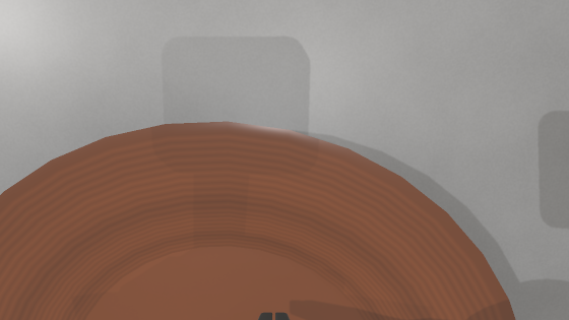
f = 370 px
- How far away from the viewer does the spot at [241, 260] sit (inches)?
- 4.6 inches
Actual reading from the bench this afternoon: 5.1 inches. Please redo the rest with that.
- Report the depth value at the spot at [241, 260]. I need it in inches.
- 5.1 inches
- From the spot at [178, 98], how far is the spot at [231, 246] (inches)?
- 2.1 inches
